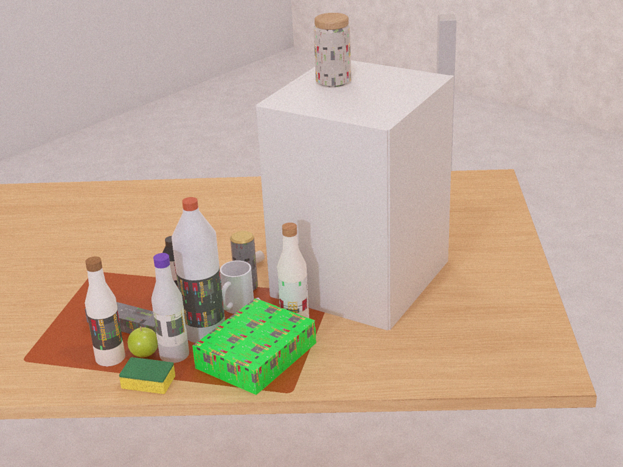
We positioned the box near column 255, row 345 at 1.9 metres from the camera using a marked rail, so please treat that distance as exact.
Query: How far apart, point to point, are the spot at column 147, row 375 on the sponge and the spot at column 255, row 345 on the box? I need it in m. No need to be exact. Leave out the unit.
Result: 0.2
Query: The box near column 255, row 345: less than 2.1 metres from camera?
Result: yes
